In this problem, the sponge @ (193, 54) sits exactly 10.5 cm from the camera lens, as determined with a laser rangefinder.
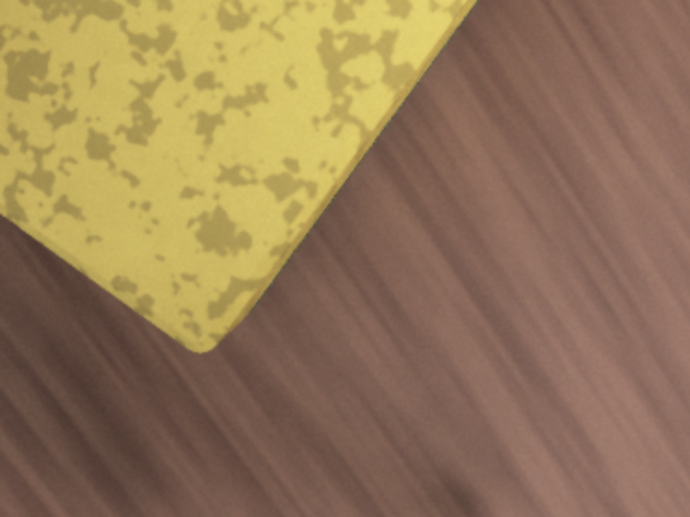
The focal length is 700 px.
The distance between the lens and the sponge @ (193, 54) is 10.5 cm.
